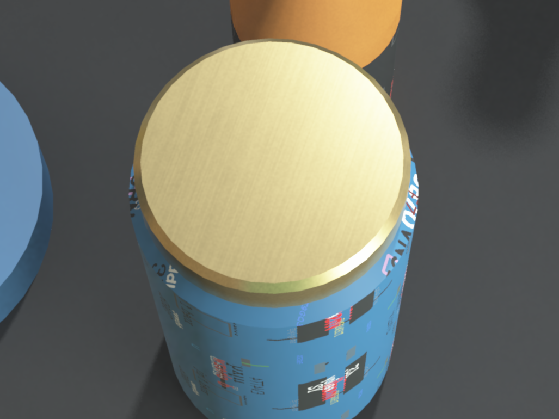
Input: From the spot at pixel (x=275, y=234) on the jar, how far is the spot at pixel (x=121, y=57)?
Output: about 20.6cm
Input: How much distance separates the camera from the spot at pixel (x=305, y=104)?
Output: about 39cm
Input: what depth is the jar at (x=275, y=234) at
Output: about 37.7cm
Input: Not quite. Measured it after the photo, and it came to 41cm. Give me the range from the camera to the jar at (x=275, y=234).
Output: 41cm
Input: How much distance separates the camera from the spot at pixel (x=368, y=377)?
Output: about 51.8cm
